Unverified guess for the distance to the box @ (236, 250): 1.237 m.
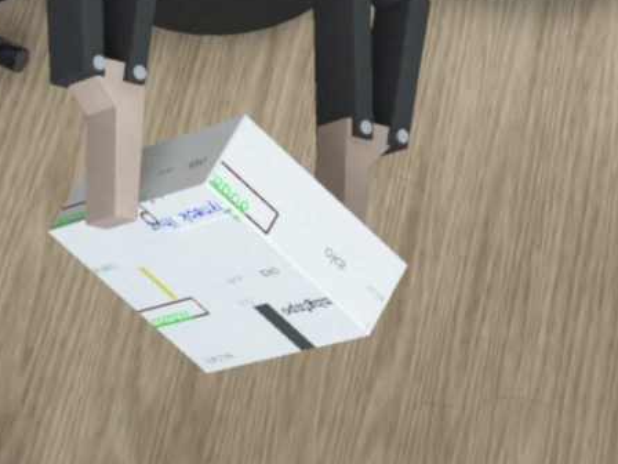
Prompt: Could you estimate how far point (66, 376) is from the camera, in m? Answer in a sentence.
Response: The z-distance from the camera to point (66, 376) is 1.482 m.

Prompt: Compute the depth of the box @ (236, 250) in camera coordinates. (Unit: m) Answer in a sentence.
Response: The box @ (236, 250) sits 1.126 m from the camera.

